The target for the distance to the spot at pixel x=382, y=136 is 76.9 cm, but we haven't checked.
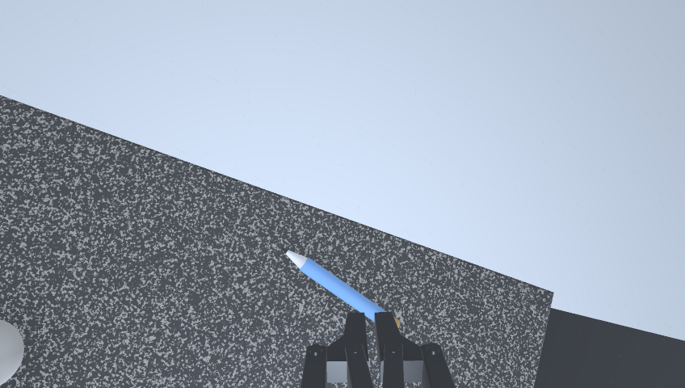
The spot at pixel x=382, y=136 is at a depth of 99.2 cm.
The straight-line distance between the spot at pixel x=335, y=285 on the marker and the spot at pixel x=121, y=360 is 16.6 cm.
